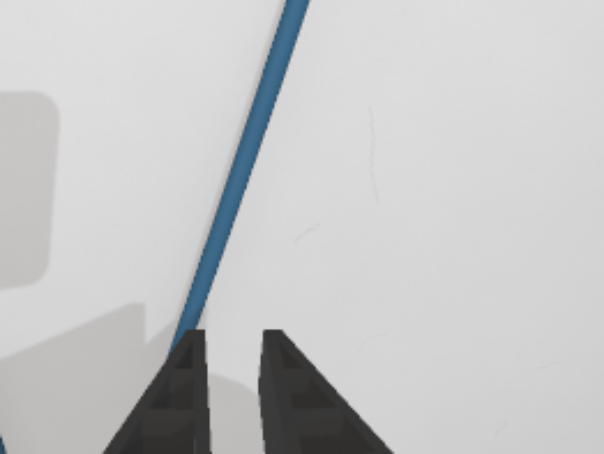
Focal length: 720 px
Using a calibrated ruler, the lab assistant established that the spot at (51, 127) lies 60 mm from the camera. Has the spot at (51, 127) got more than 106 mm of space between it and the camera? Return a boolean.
false
